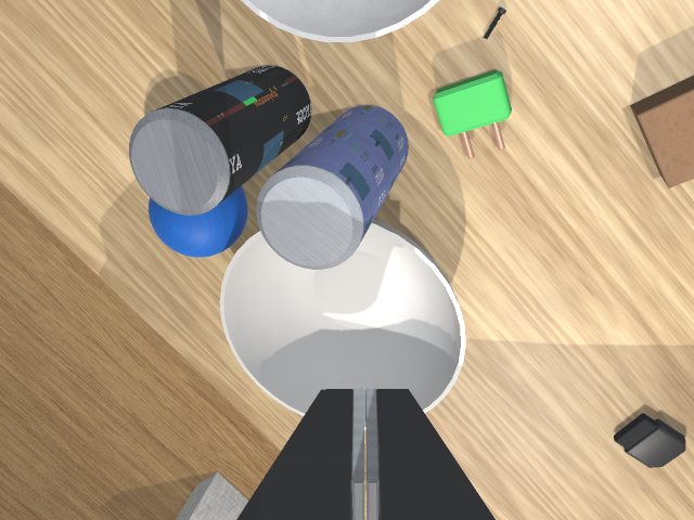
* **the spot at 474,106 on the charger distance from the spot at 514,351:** 18.7 centimeters
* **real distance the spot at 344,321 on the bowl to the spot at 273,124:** 18.2 centimeters
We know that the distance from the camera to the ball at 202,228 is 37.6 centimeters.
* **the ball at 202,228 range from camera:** 37.6 centimeters
